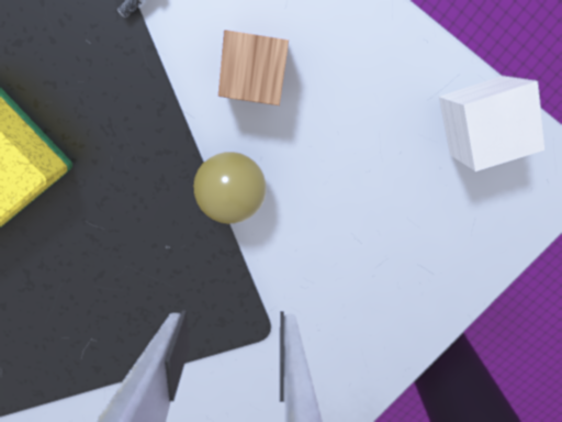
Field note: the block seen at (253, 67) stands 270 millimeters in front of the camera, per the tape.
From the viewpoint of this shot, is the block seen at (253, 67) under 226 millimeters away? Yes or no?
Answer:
no
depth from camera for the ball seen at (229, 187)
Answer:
285 millimeters
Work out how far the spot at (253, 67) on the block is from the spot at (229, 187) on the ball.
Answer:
77 millimeters
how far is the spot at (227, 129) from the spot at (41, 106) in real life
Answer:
136 millimeters
